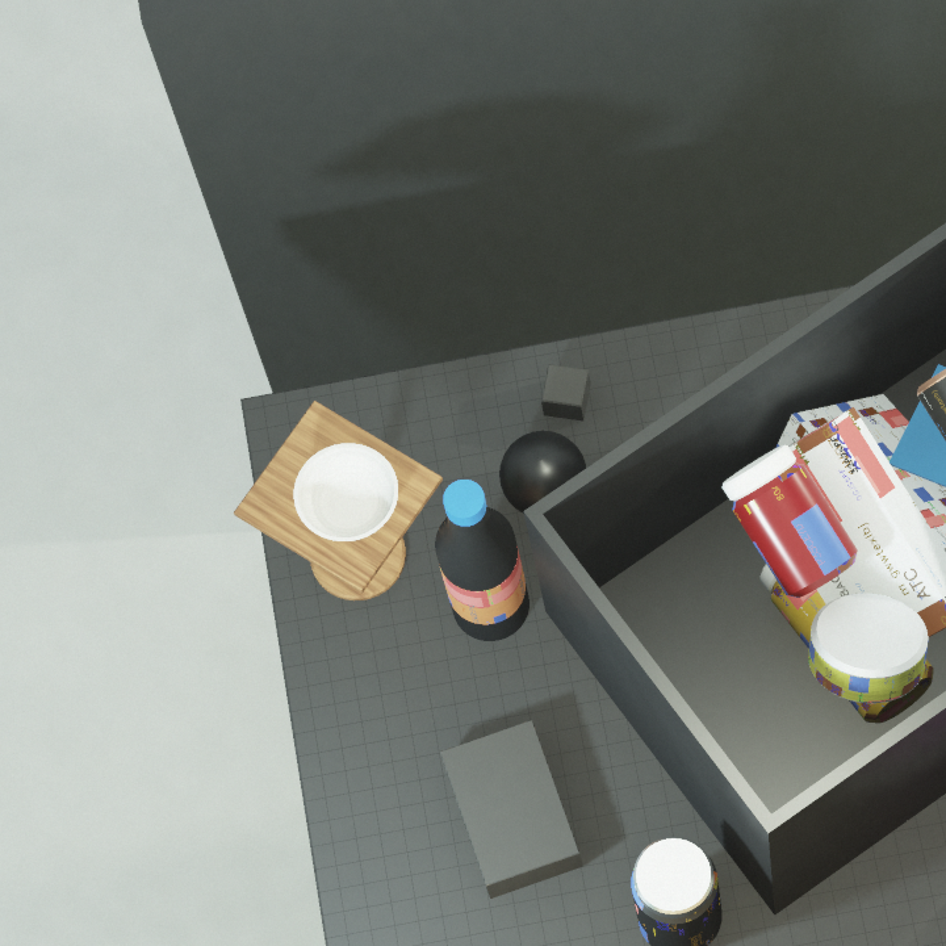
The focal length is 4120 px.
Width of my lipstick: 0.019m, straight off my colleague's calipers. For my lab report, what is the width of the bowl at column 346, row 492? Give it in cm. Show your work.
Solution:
Depth ~ 306.4 cm
Edges: (294, 492), (397, 492)
Size in pixels = 397 - 294 = 103 px
Real size = depth * size in pixels / focal length = 306.4 * 103 / 4120 = 7.7 cm
